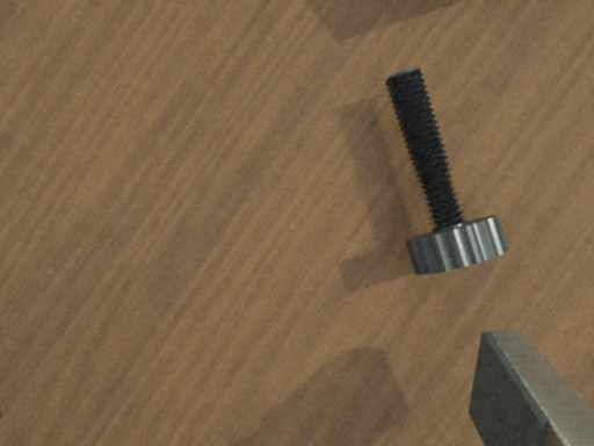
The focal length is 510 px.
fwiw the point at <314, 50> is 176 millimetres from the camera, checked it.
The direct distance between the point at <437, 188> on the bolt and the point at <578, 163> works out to 53 millimetres.
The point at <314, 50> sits 176 millimetres from the camera.
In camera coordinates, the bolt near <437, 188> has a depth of 153 millimetres.
